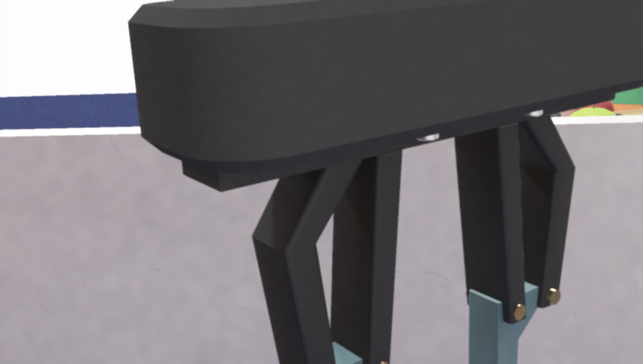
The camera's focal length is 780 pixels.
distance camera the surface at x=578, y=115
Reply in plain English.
It's 0.854 m away.
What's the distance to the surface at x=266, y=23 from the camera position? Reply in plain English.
0.136 m, roughly.
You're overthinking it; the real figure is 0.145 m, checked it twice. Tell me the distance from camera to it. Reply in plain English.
That's 0.145 m.
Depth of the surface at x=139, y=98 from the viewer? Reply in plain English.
That's 0.172 m.
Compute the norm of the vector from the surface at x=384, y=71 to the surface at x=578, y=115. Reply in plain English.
It comes to 0.804 m.
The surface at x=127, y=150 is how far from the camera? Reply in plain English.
The depth is 0.602 m.
